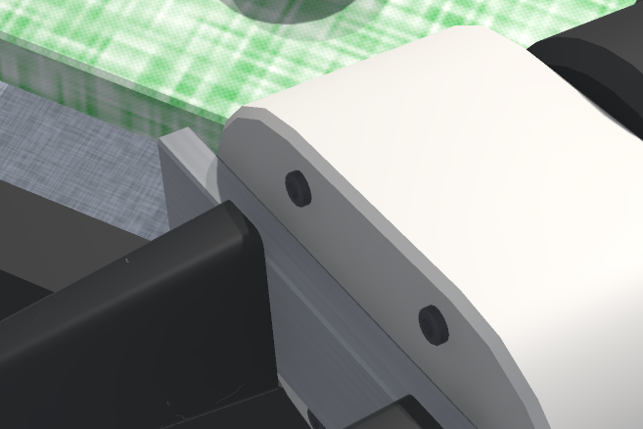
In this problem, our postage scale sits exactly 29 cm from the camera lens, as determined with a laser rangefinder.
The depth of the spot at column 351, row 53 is 76.3 cm.
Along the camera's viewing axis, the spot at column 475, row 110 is 27.5 cm out.
